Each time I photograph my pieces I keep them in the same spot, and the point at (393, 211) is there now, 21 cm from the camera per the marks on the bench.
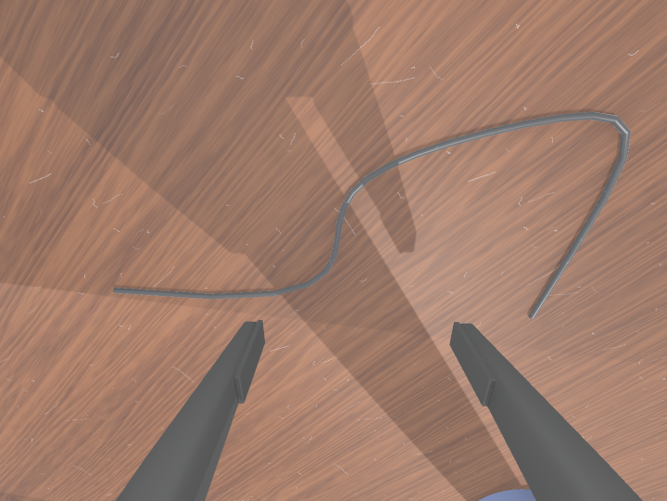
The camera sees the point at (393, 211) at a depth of 21 cm.
